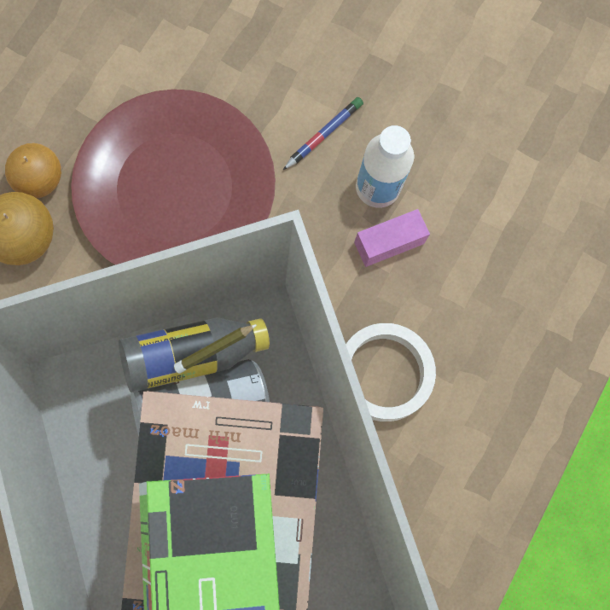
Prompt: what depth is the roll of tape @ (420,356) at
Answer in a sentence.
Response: The z-distance from the camera to the roll of tape @ (420,356) is 930 millimeters.

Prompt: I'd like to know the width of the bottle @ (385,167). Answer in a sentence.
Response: Edge to edge, the bottle @ (385,167) spans 48 millimeters.

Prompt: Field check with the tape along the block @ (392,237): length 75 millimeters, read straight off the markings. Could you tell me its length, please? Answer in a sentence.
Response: The longest visible dimension of the block @ (392,237) is 75 millimeters.

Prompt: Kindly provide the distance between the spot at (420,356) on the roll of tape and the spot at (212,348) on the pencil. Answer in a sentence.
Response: The Euclidean distance from the spot at (420,356) on the roll of tape to the spot at (212,348) on the pencil measures 249 millimeters.

